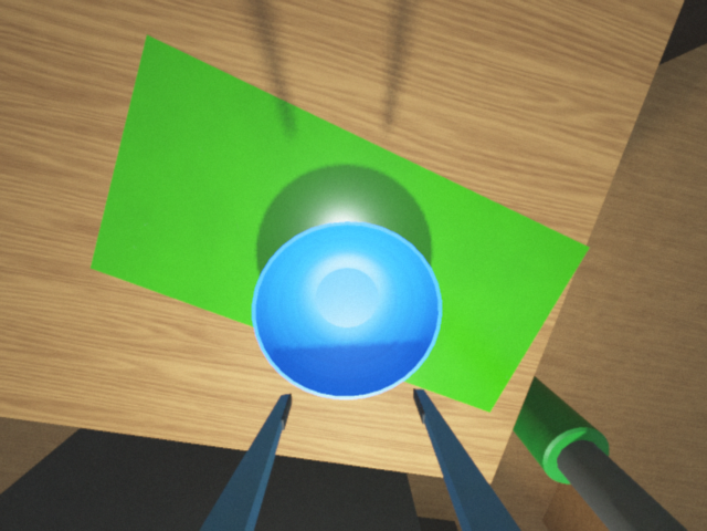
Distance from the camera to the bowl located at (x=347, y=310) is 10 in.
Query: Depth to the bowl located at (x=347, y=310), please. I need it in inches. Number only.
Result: 10
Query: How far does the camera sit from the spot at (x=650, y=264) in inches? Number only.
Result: 39
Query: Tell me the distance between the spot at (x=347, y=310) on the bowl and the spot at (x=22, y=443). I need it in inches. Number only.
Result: 65
